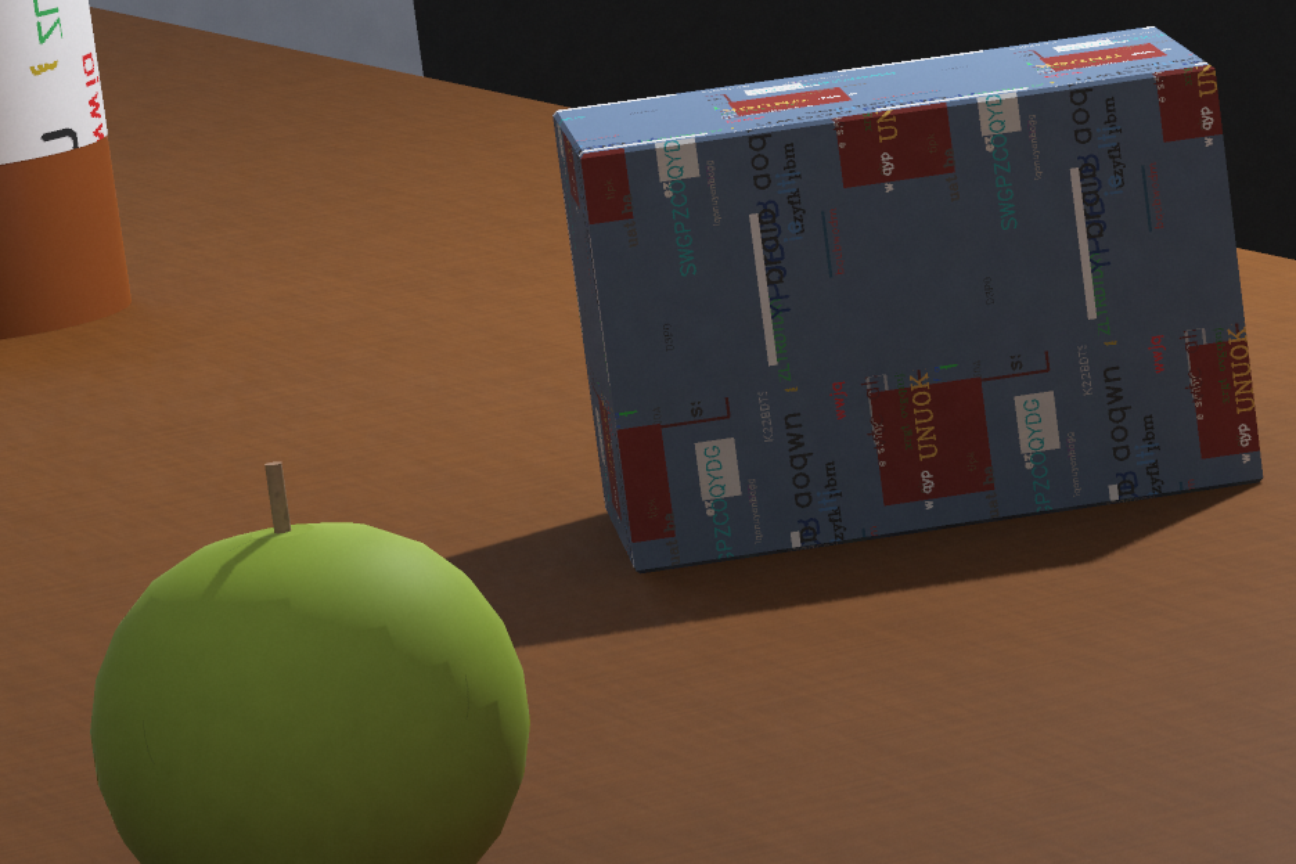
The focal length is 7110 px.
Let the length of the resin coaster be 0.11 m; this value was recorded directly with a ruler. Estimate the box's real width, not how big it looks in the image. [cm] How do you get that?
Distance from the camera: about 128.3 cm
Edges: (583, 344), (1236, 251)
Size in the image = sqrt((1236 - 583)^2 + (344 - 251)^2) = 660 px
Real size = distance from the camera * size in the image / focal length = 128.3 * 660 / 7110 = 11.9 cm
